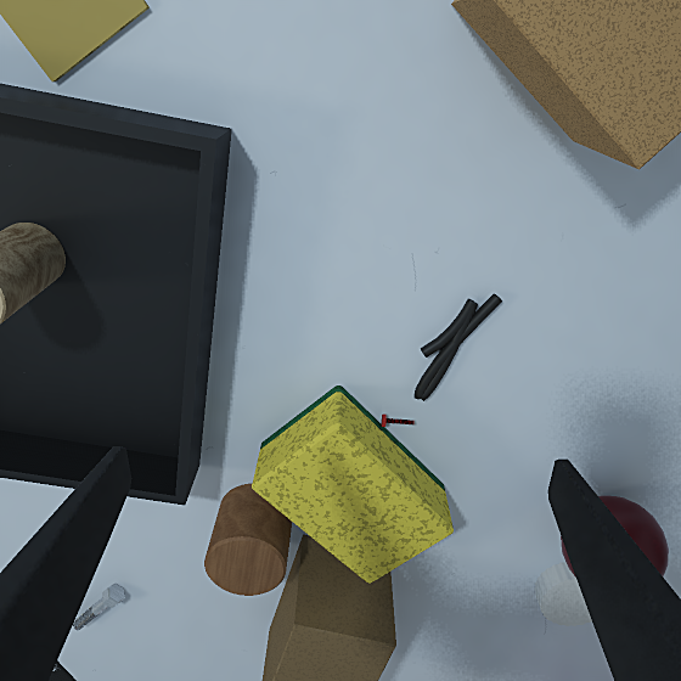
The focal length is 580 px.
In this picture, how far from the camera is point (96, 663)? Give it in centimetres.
44
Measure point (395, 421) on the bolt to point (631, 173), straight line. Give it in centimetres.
17.2
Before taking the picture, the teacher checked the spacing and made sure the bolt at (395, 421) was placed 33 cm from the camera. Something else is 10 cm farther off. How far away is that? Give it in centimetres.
43
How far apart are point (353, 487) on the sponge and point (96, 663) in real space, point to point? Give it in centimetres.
28.4
